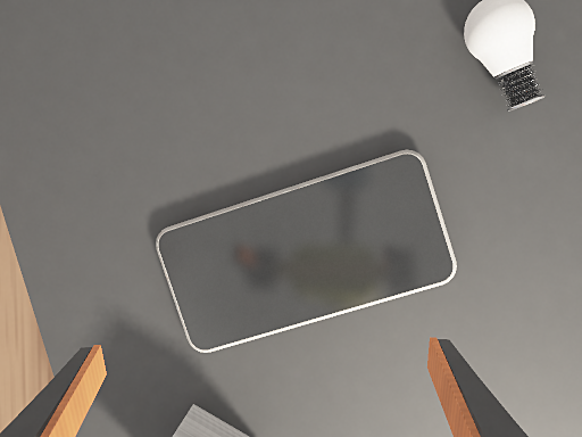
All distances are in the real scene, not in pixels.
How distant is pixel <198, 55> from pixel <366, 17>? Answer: 0.085 m
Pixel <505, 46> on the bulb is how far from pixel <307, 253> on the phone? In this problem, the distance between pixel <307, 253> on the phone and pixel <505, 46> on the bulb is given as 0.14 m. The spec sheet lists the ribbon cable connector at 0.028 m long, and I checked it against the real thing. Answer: 0.14 m
